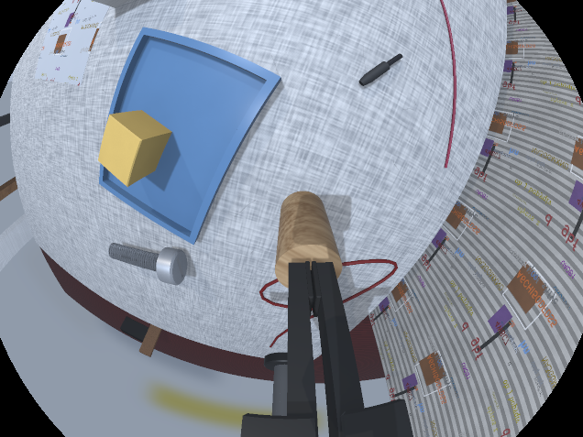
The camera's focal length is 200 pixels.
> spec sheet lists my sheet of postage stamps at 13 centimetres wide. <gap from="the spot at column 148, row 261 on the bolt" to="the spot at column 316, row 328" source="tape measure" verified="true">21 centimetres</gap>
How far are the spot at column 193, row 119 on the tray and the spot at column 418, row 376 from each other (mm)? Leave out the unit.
495
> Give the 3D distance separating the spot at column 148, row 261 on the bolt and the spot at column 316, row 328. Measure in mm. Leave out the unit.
210
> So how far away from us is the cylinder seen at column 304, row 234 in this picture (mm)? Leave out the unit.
87
